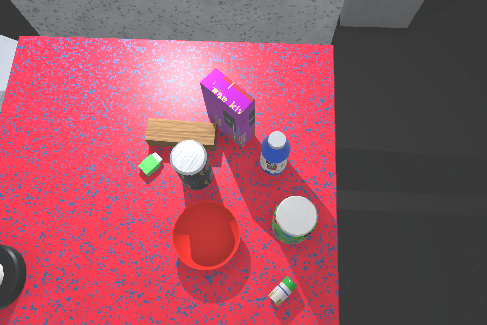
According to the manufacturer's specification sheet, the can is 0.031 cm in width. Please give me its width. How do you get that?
0.031 cm can't be right, so I'll go by the picture.
Distance ~ 70.7 cm
Endpoints: (176, 173), (208, 157)
Size in pixels = sqrt((208 - 176)**2 + (173 - 157)**2) = 36 px
Focal length ~ 400 px
Actual size = distance * size in pixels / focal length = 70.7 * 36 / 400 = 6.4 cm
